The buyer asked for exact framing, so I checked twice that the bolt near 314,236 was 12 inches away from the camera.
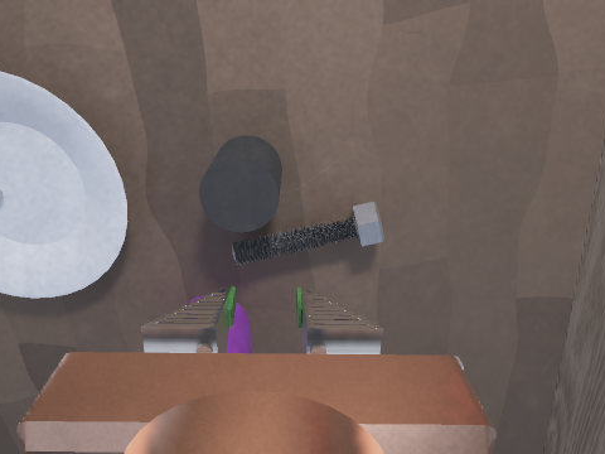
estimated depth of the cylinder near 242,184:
10 inches.
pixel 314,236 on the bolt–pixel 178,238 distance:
4 inches.
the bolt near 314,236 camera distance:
12 inches.
